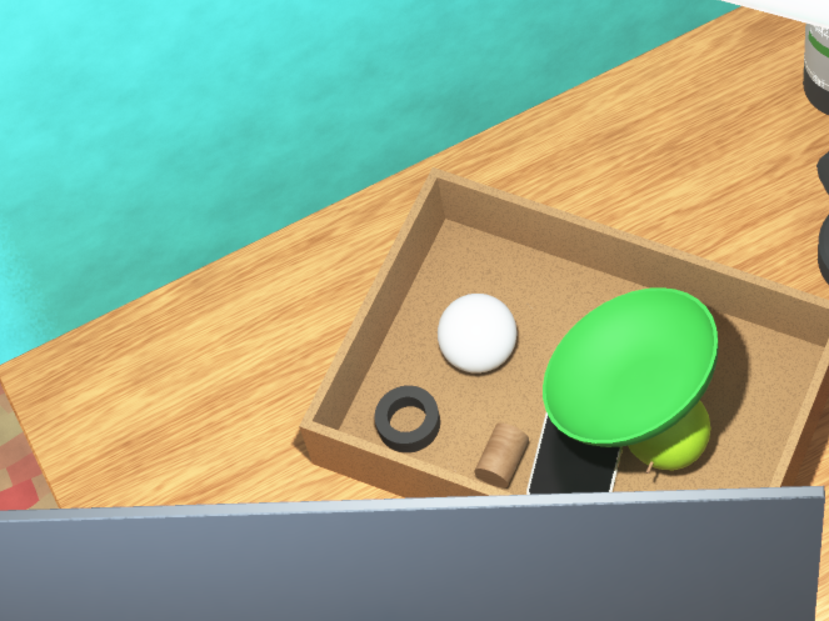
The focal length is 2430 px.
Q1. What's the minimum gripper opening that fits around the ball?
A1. 0.2 ft

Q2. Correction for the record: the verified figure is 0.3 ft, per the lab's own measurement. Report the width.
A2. 0.3 ft

